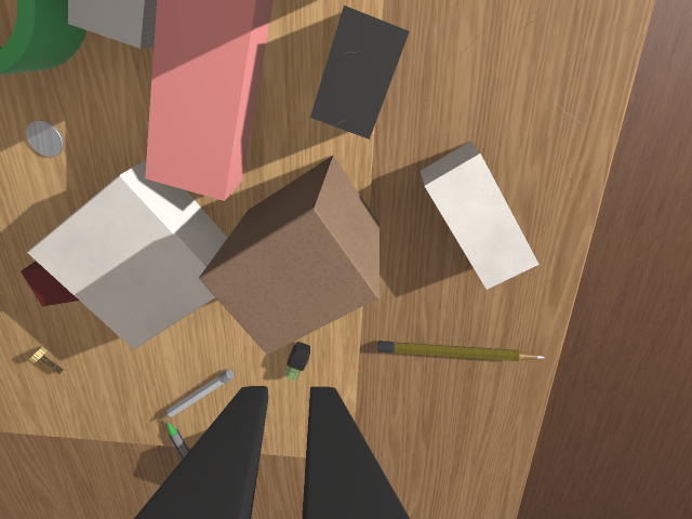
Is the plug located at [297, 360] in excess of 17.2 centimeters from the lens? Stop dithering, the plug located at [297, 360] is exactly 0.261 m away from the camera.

Yes

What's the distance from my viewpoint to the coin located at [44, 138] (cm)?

21.9 centimeters

